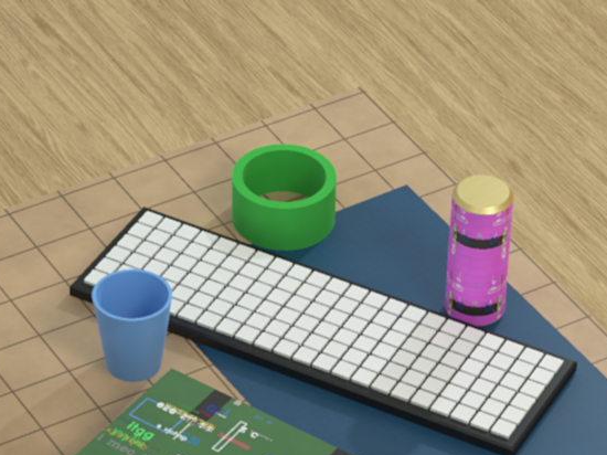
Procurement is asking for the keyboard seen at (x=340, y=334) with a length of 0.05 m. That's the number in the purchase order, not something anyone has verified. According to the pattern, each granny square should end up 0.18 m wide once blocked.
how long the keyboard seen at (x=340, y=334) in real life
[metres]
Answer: Roughly 0.43 m
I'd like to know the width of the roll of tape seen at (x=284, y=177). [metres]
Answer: Roughly 0.09 m
